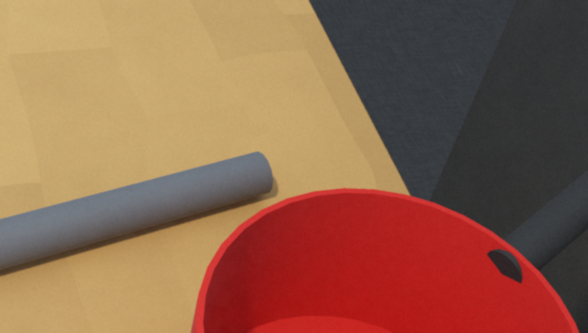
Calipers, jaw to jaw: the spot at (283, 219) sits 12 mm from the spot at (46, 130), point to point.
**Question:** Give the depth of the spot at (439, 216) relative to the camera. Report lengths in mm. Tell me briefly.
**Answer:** That's 534 mm.

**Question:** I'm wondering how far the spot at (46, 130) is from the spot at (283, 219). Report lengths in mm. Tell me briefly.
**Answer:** 12 mm can't be right. It looks like about 192 mm.

